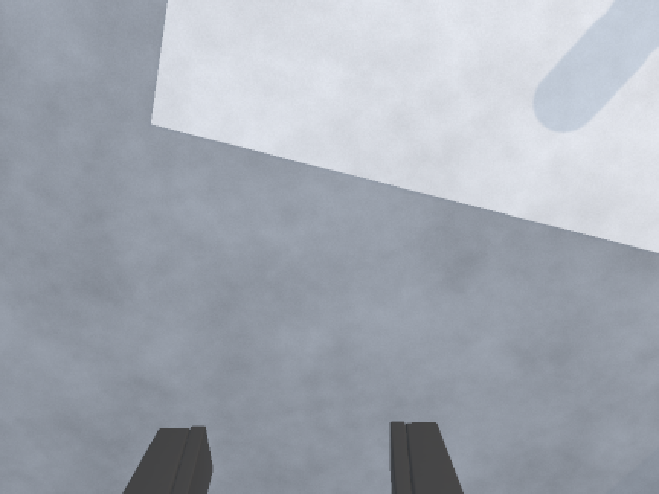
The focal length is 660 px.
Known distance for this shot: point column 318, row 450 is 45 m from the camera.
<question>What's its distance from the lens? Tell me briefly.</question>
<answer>It looks closer to 45.4 cm, so I'd double-check that 45 m.</answer>
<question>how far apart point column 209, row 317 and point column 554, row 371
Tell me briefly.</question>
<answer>It's about 21.8 cm.</answer>
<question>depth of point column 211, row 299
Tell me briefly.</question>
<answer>Estimated at 39.9 cm.</answer>
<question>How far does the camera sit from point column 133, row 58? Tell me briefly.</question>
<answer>The camera is 33.2 cm from point column 133, row 58.</answer>
